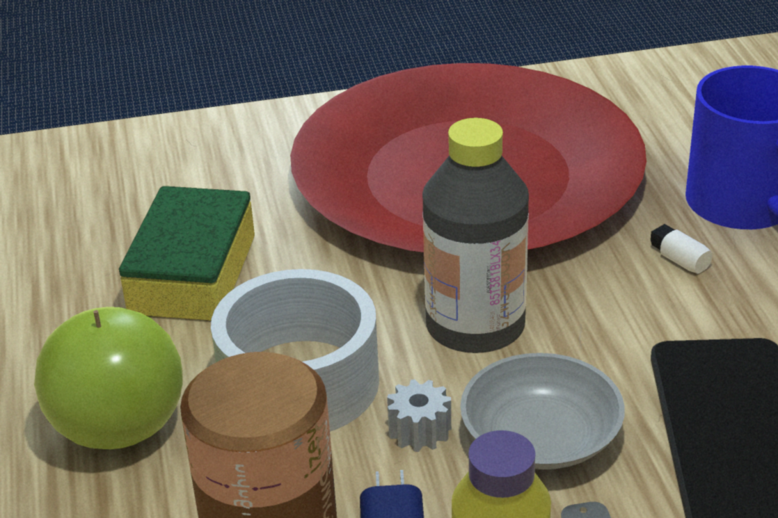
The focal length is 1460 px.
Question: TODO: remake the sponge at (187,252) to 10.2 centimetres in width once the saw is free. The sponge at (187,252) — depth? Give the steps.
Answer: True size ≈ 7.5 cm
Edge pixels: (129, 248), (245, 257)
Apparent size = √((245 − 129)² + (257 − 248)²) = 116 px
Depth = focal length × true size / apparent size = 1460 × 7.5 / 116 = 94.4 cm
